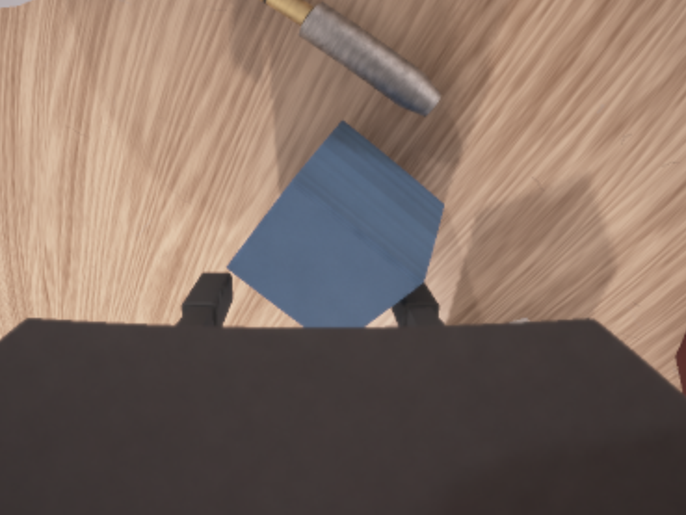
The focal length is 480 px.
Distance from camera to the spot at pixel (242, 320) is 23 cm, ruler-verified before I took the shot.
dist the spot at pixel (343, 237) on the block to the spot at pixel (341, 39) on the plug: 5 cm.
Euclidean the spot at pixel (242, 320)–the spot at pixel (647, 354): 18 cm.
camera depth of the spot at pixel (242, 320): 23 cm.
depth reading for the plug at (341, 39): 12 cm.
